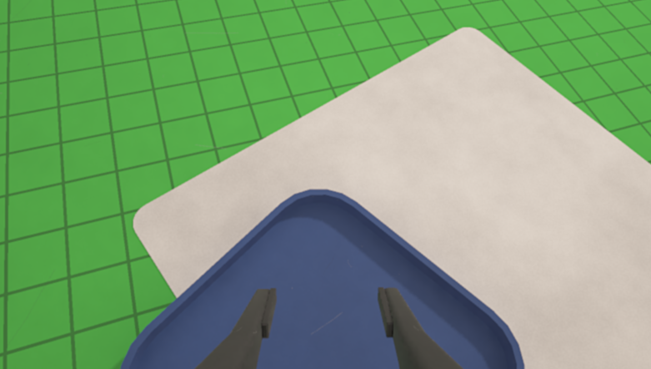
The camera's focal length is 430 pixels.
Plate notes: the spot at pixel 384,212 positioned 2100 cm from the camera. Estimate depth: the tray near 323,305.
20 cm
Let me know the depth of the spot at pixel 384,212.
It looks closer to 23.1 cm, so I'd double-check that 2100 cm.
